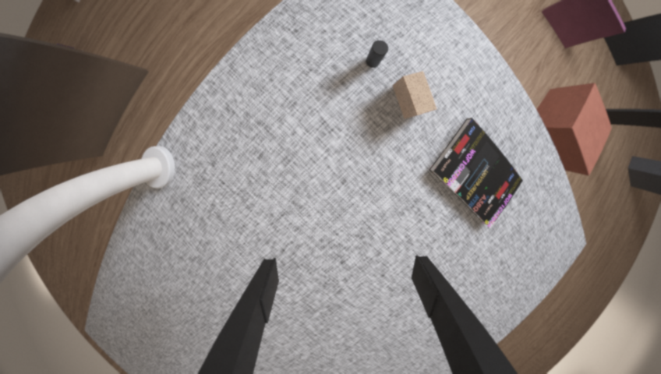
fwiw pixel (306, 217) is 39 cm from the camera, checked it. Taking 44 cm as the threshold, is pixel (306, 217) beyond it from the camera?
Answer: No.
